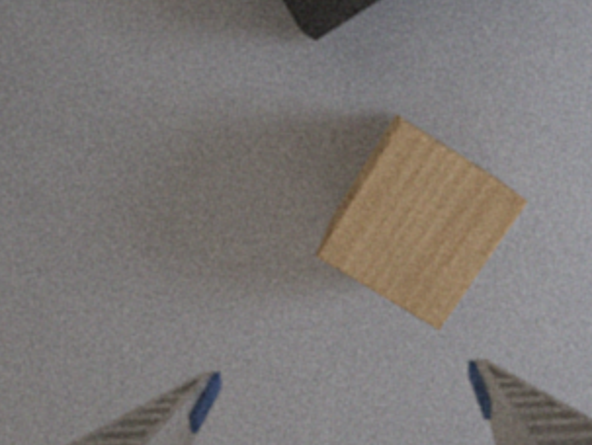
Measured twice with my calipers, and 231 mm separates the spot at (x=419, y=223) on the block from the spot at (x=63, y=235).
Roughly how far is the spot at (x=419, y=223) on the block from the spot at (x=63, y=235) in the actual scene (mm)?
231 mm
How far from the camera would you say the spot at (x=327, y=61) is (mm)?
334 mm
